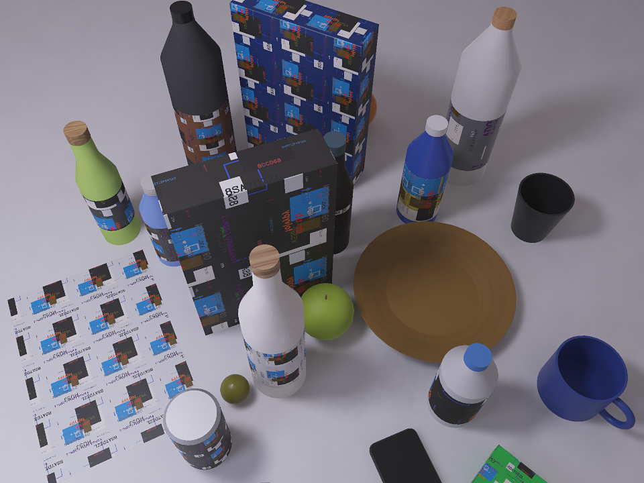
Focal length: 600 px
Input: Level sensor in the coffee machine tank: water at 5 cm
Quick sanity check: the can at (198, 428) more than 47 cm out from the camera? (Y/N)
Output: Y.
